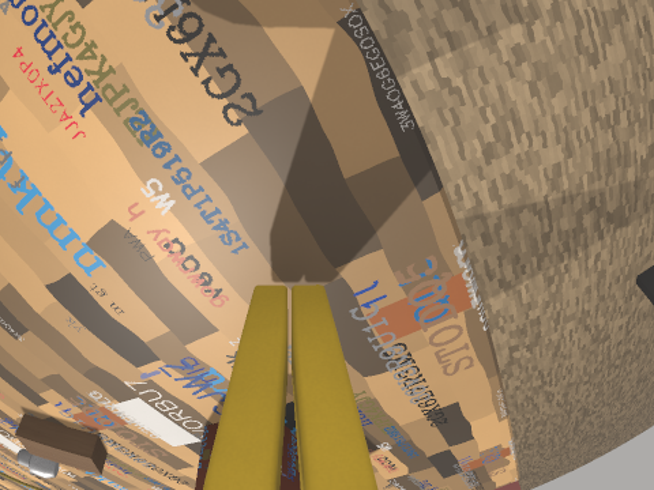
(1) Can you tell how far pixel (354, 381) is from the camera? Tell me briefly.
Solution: Maybe 16.3 centimetres.
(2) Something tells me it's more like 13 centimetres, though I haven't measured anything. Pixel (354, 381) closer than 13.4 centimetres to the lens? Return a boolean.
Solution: False
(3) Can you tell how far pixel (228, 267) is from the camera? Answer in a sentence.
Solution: The camera is 12.3 centimetres from pixel (228, 267).
